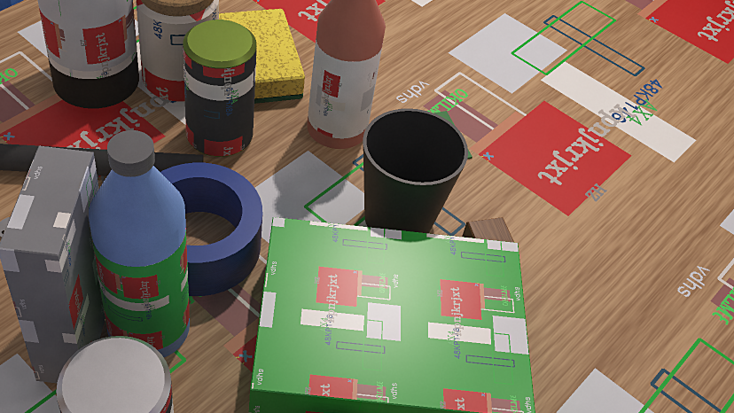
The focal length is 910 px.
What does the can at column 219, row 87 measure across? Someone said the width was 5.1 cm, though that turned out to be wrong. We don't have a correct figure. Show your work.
Distance from the camera ≈ 83.1 cm
Endpoints: (184, 88), (254, 88)
Apparent span = 254 - 184 = 70 px
Physical span = distance from the camera · apparent span / focal length = 83.1 · 70 / 910 = 6.4 cm
